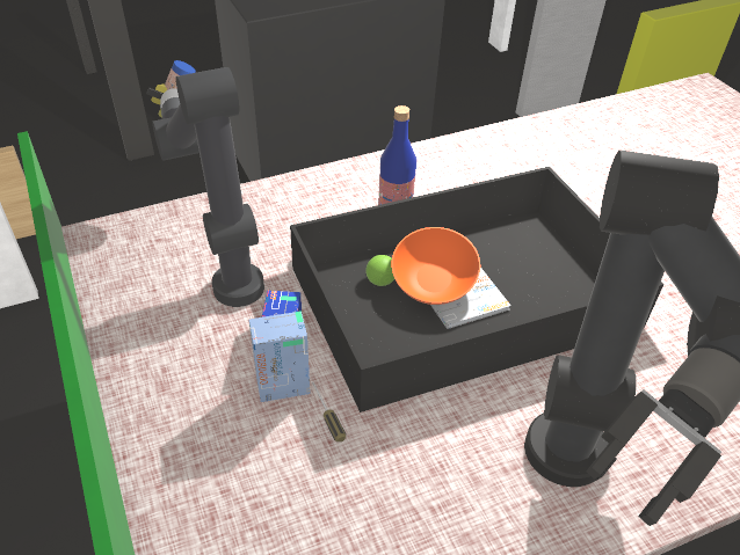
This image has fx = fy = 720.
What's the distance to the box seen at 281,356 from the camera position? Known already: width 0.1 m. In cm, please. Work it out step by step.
Physical span = 10.0 cm (given)
Opposite edges: (254, 360), (308, 353)
Apparent span = sqrt((308 - 254)**2 + (360 - 353)**2) = 54 px
Distance from the camera = focal length * physical span / apparent span = 720 * 10.0 / 54 = 133.3 cm
